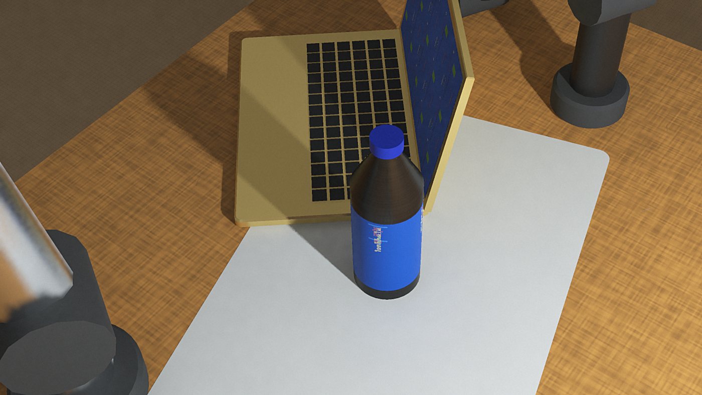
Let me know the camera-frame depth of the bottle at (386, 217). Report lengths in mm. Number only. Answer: 856
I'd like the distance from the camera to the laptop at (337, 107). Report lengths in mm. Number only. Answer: 1119
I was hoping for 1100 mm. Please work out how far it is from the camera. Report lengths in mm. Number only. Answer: 1119
